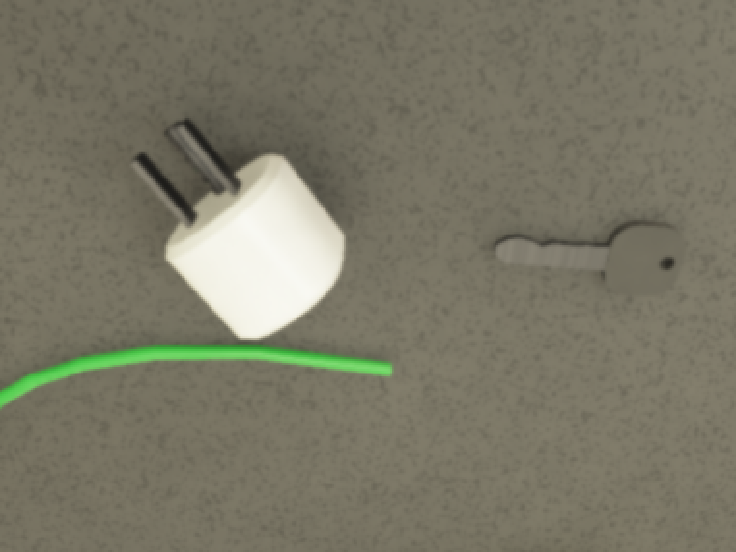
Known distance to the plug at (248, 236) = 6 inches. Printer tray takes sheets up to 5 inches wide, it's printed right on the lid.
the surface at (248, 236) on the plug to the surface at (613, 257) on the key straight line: 4 inches.
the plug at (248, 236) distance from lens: 6 inches.
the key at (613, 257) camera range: 7 inches.
